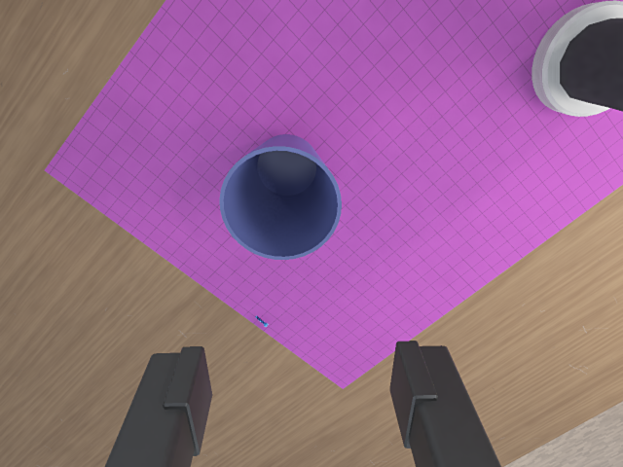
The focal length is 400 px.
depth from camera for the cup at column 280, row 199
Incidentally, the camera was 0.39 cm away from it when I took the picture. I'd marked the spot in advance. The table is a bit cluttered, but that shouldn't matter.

Roughly 0.39 m. The 0.39 cm figure must have the wrong number or unit.

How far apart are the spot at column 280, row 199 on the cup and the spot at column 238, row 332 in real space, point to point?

0.185 m

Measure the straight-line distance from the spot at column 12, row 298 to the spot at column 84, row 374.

0.128 m

